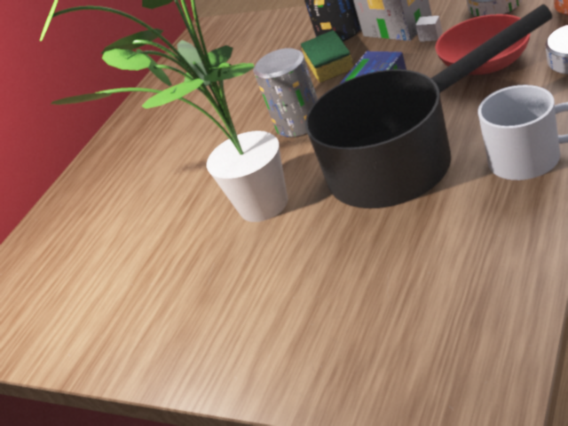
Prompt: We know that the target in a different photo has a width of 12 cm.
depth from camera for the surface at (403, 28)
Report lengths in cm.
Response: Roughly 129.1 cm.

